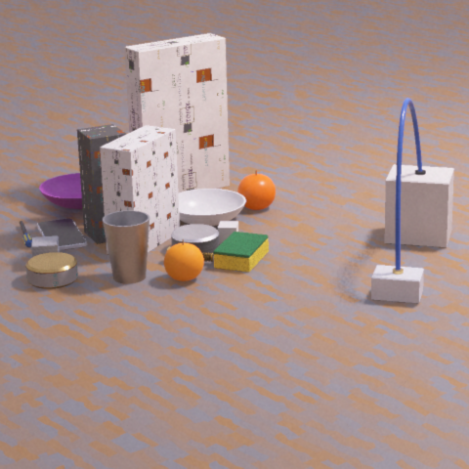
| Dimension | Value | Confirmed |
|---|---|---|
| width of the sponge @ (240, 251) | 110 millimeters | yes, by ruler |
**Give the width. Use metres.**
0.11 m

